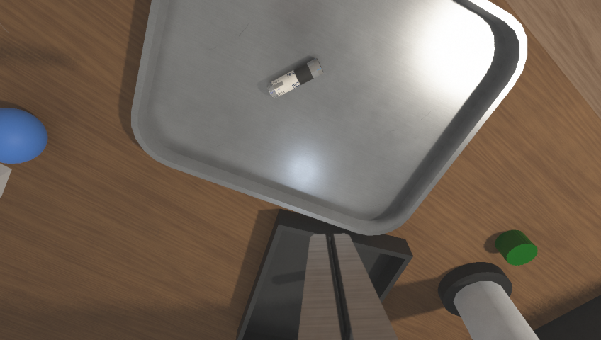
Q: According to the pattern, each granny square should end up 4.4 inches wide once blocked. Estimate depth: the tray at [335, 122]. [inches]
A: about 11.7 inches
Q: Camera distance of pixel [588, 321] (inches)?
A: about 17 inches
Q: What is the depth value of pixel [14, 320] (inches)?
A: about 17.5 inches
